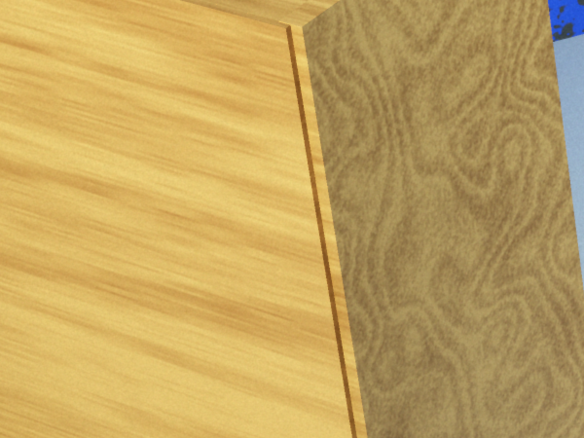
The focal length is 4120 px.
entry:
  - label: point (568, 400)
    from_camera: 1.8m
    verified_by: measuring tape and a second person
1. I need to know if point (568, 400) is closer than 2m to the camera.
yes
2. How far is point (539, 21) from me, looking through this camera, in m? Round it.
1.7m
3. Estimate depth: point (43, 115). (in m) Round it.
1.7m
